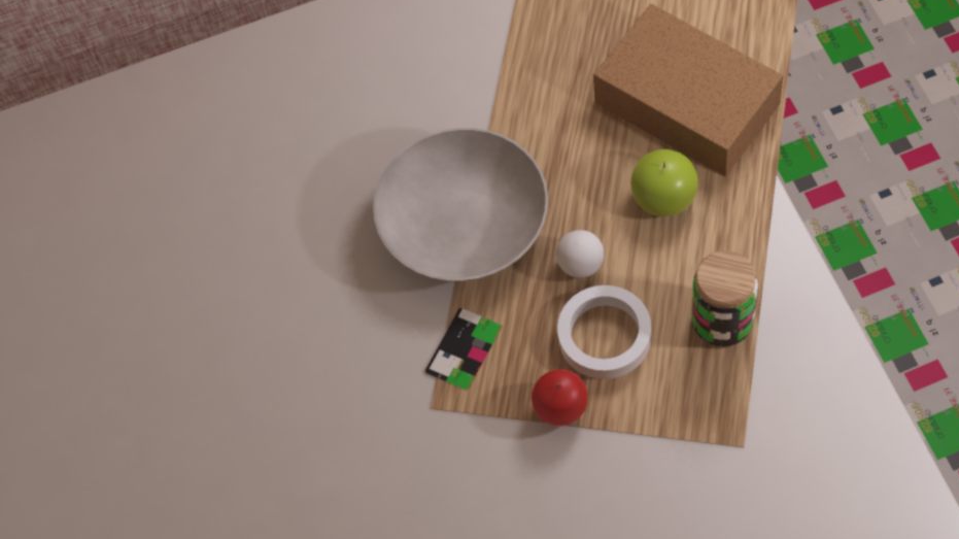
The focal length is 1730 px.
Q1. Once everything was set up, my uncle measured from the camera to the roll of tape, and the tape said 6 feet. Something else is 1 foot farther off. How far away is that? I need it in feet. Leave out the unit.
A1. 7

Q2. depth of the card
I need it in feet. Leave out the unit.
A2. 6

